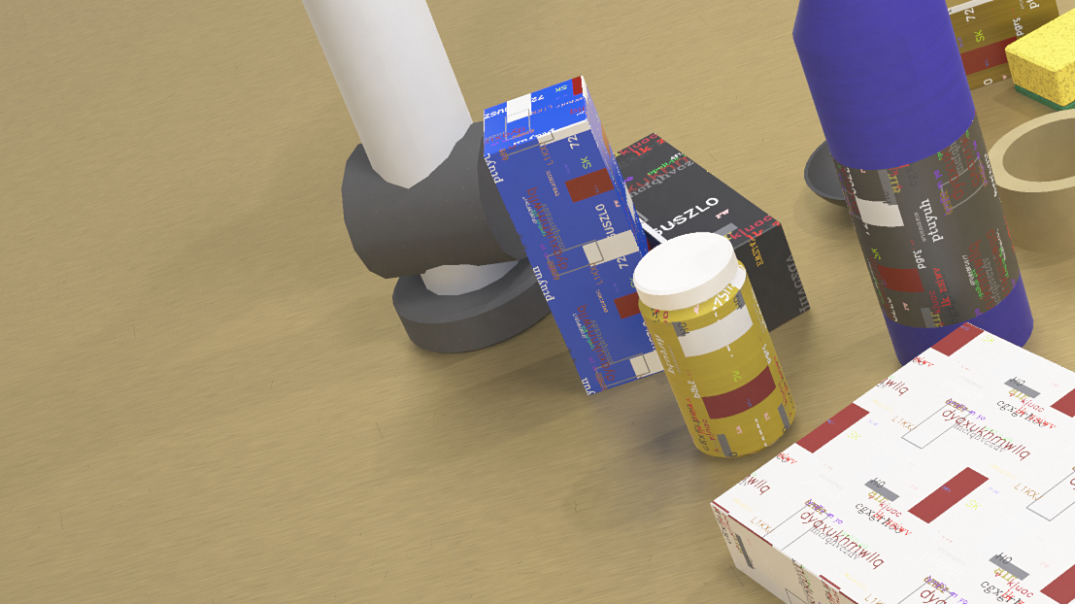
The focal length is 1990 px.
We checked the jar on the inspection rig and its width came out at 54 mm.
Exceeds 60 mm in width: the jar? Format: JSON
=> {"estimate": false}
